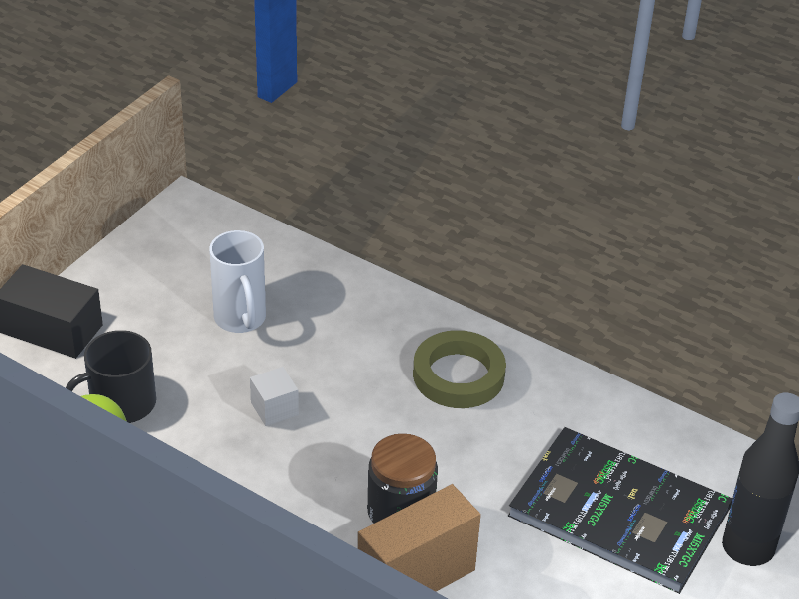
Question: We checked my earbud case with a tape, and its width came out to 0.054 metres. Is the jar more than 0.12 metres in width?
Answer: No.

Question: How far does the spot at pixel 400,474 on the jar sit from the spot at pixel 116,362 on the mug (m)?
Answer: About 0.42 metres apart.

